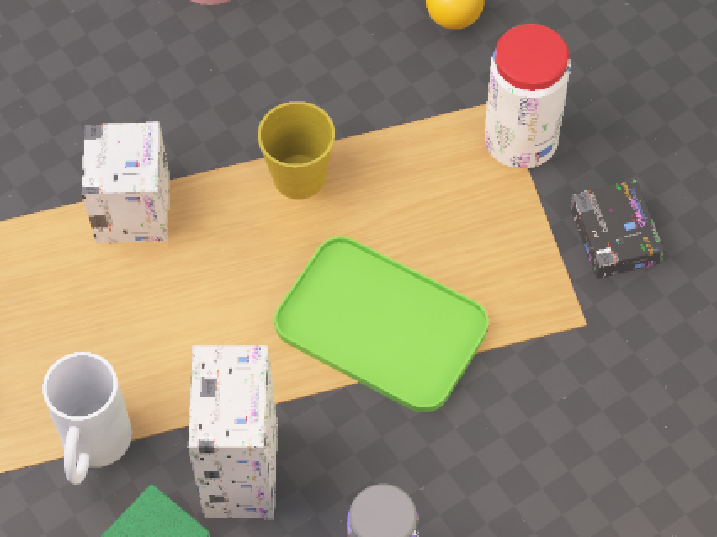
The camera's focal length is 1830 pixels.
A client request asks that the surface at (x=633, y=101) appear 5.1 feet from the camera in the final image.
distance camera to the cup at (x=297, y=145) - 5.9 feet.
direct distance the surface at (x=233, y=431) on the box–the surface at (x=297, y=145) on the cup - 1.3 feet.
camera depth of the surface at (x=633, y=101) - 6.1 feet.
